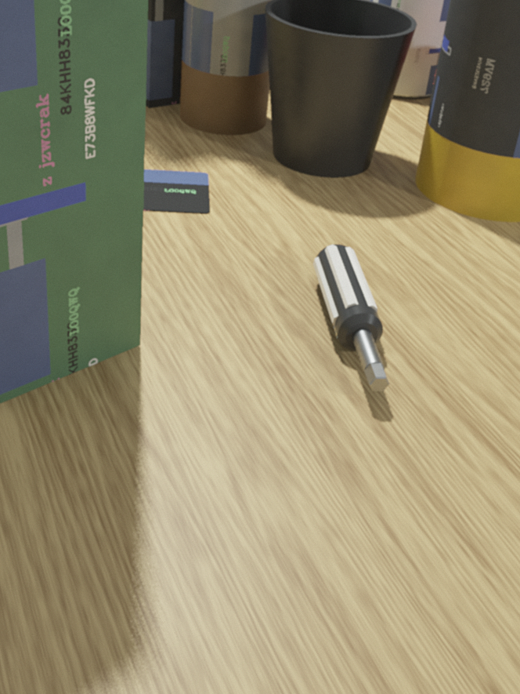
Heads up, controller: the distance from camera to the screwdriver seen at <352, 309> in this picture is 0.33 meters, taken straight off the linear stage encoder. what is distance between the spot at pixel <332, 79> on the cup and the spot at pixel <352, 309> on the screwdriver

About 0.147 meters.

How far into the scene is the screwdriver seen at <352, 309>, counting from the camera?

0.33 meters.

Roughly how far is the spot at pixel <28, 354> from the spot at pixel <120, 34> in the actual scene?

About 0.102 meters.

